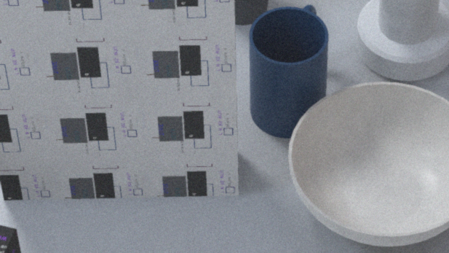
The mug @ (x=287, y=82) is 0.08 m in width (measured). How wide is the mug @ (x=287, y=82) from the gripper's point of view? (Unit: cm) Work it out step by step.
Actual span ≈ 8.0 cm (given)
So the width is 8.0 cm.
